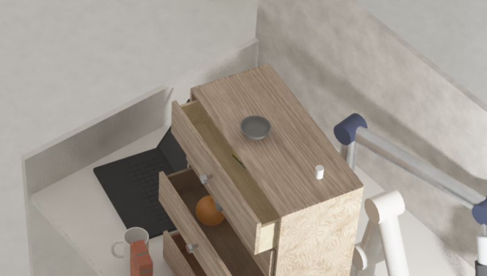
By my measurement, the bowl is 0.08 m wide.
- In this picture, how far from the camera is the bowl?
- 3.84 m
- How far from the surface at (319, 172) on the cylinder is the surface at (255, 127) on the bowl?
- 0.23 m
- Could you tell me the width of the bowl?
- 0.08 m
